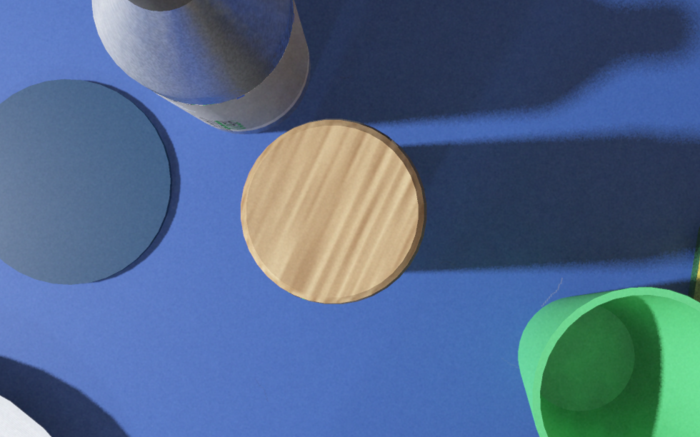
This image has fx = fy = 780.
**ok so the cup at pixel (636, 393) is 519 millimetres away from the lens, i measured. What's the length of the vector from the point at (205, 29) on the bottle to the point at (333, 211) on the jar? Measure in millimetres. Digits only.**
95

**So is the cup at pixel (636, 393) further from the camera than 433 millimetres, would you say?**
Yes.

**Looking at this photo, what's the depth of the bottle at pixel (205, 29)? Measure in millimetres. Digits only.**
334

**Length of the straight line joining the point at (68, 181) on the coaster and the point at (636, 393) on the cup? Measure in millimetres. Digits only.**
413

